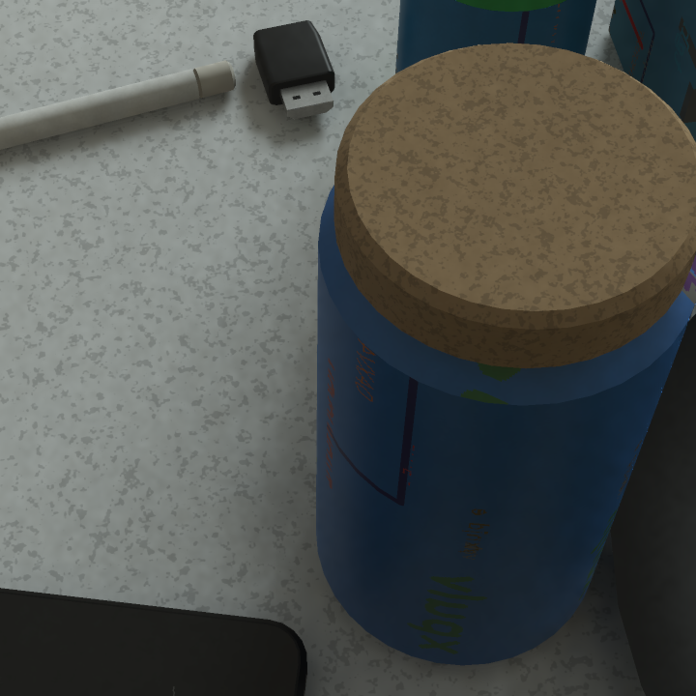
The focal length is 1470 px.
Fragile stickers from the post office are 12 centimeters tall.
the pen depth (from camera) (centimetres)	42.6
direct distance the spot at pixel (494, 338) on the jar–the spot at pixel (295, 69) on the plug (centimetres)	22
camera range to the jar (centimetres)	22.9
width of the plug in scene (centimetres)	2.1
